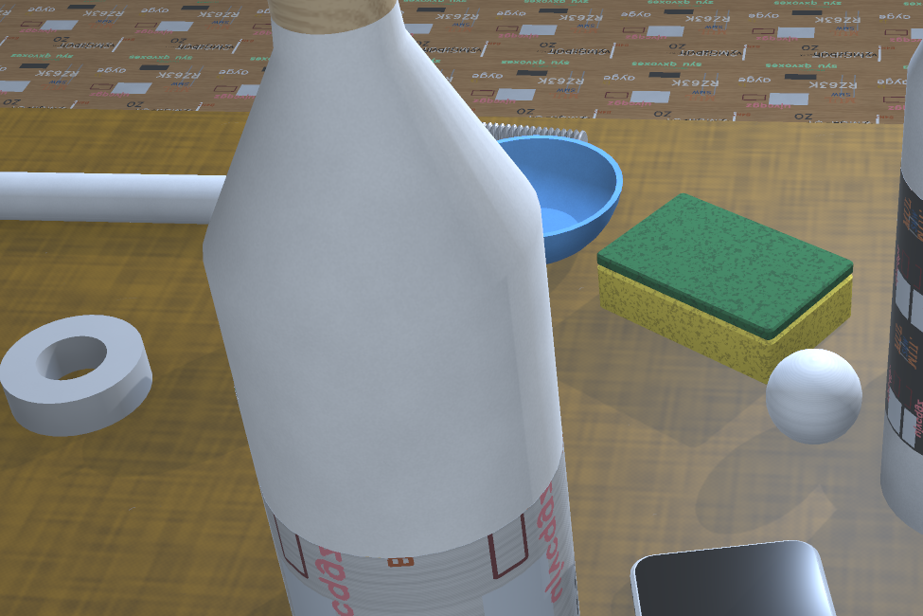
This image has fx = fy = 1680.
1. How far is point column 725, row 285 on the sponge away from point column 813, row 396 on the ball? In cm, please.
8.6 centimetres
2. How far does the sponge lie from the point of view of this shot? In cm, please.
74.4 centimetres
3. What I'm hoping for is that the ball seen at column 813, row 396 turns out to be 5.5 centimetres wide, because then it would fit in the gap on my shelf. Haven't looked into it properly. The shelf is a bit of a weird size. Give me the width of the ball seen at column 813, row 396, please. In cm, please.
3.9 centimetres
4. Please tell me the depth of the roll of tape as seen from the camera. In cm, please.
73.7 centimetres
